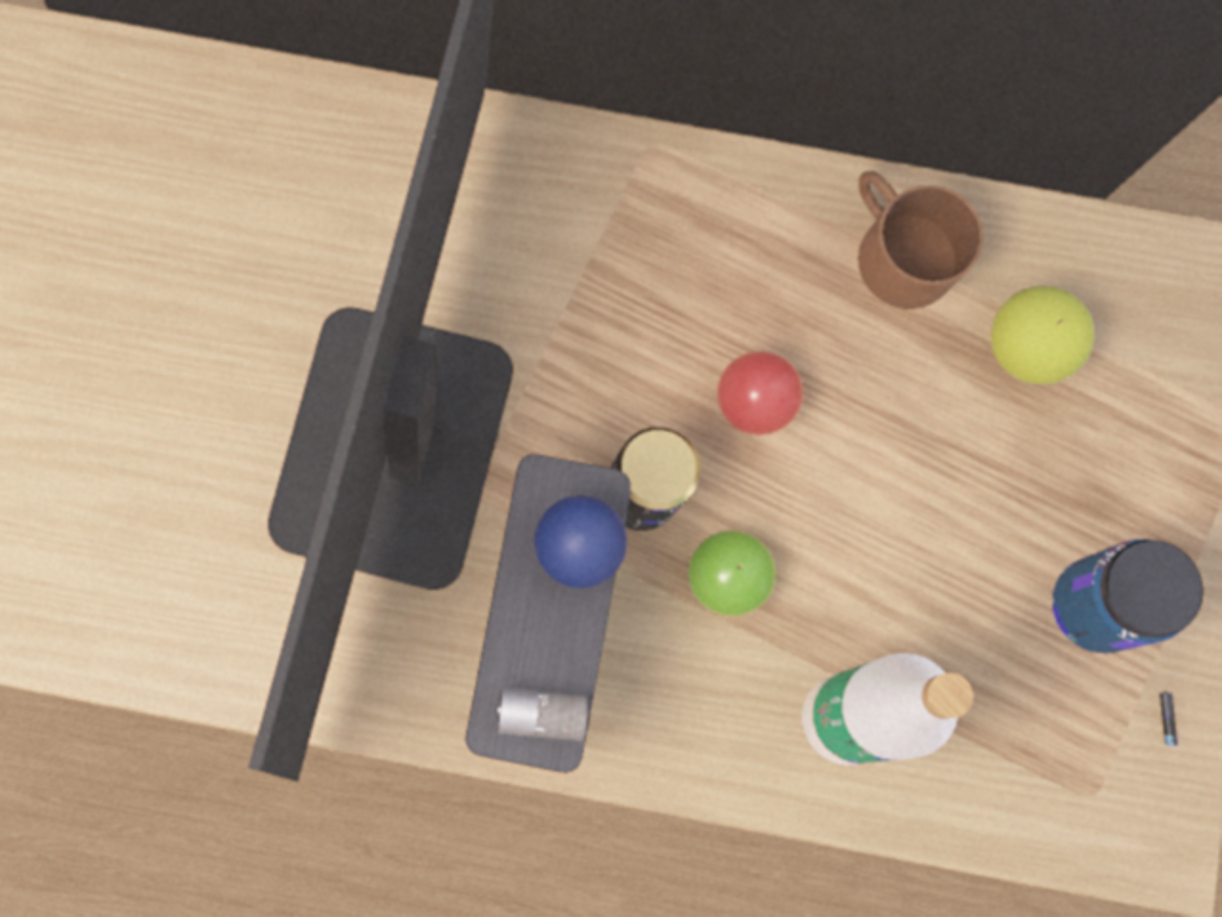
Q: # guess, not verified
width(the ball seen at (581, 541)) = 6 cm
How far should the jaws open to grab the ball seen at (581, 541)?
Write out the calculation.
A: Depth ≈ 131.6 cm
Endpoints: (535, 541), (627, 541)
Span in pixels = 627 − 535 = 92 px
Focal length ≈ 1860 px
True span = depth × span in pixels ÷ focal length = 131.6 × 92 ÷ 1860 = 6.5 cm
